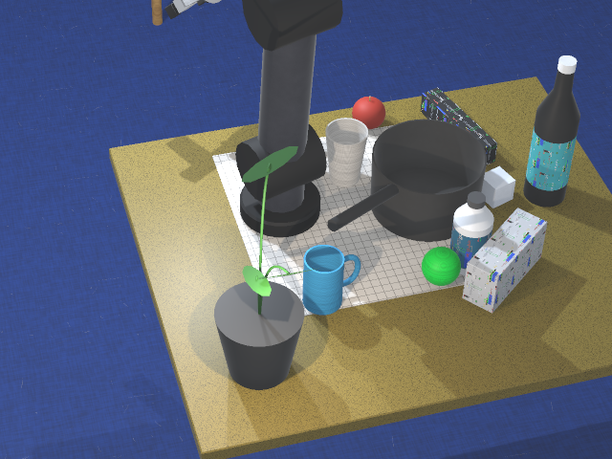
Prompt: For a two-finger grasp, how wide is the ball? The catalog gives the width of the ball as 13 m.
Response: I think there's been a mix-up: it looks like 0.06 m, not 13 m.

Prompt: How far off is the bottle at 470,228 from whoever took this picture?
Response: Approx. 2.54 m

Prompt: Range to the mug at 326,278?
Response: Approx. 2.48 m

